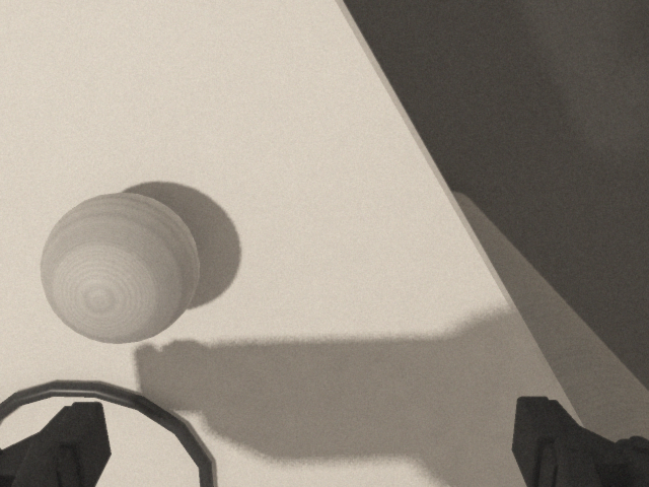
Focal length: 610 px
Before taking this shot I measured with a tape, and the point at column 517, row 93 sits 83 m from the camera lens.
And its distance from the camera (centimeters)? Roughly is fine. Roughly 83 centimetres. The 83 m figure must have the wrong number or unit.
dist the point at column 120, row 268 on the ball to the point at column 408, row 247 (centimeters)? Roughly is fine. 9 centimetres.
